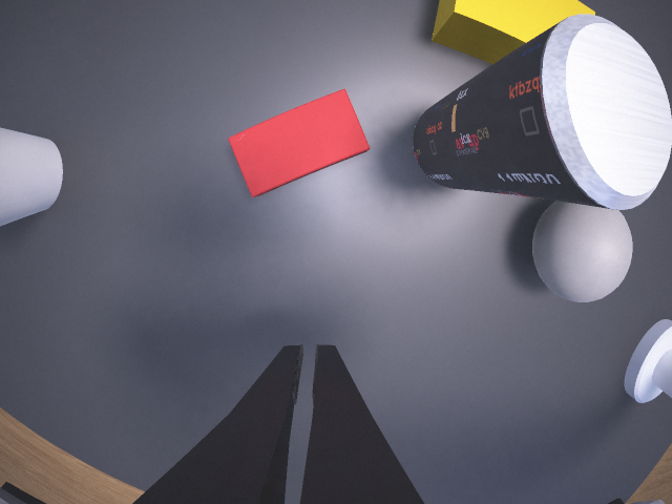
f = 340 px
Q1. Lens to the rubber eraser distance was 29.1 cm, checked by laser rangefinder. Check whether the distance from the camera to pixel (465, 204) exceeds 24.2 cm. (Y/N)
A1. N

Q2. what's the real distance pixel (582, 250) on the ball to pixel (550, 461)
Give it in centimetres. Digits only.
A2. 26

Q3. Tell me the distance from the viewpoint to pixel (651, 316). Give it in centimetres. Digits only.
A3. 21.7

